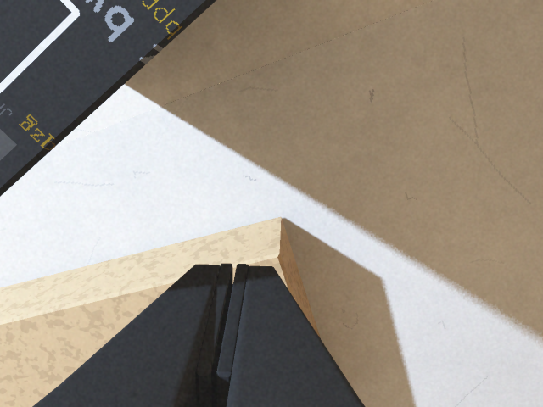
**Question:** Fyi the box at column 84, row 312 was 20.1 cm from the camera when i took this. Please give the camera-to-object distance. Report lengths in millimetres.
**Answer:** 201

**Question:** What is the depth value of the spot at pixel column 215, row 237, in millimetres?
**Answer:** 213

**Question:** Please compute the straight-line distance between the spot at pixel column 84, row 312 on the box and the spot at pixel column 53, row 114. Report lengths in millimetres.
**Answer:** 127

